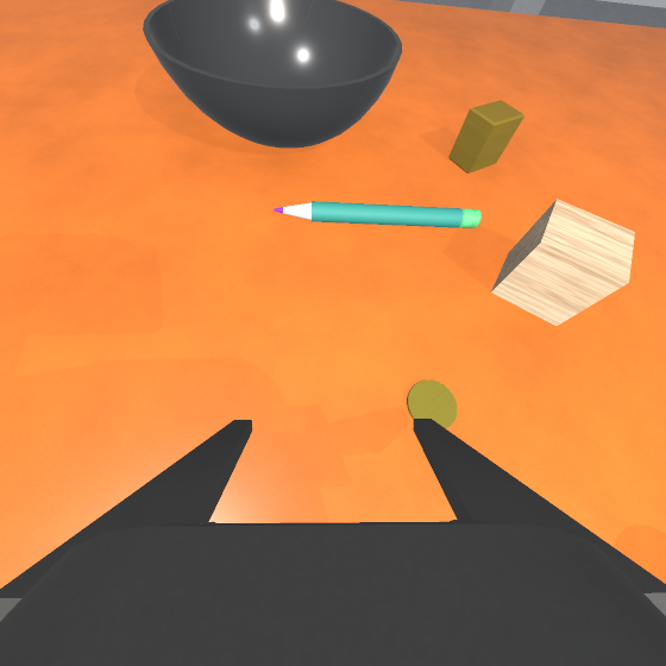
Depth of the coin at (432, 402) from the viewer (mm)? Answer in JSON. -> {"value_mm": 116}
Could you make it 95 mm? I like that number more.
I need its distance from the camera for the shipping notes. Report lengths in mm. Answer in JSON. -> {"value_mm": 116}
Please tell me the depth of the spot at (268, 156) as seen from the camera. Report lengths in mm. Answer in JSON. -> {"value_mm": 190}
